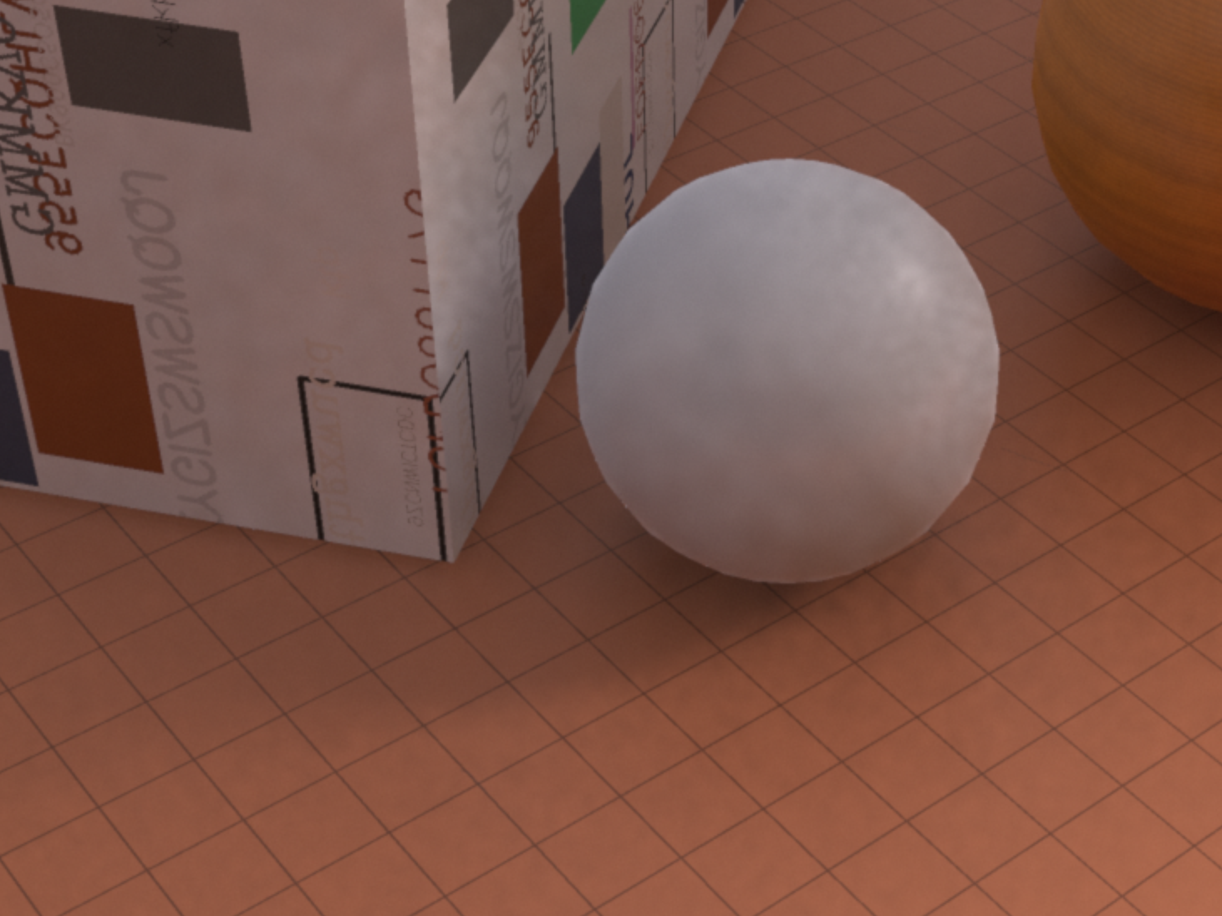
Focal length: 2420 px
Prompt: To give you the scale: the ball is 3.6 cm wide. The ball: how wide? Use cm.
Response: 3.6

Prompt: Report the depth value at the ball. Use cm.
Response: 19.6

